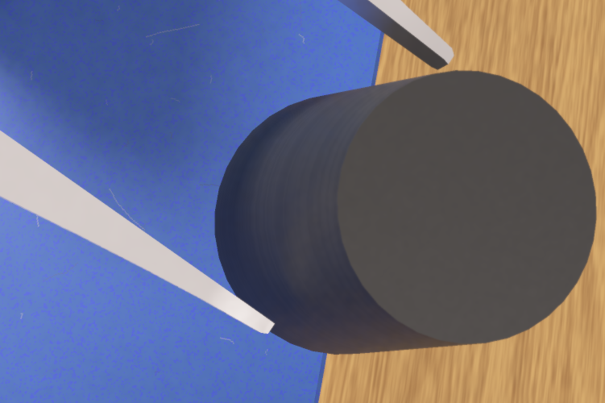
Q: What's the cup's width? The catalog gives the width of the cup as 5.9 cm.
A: 5.9 cm wide.
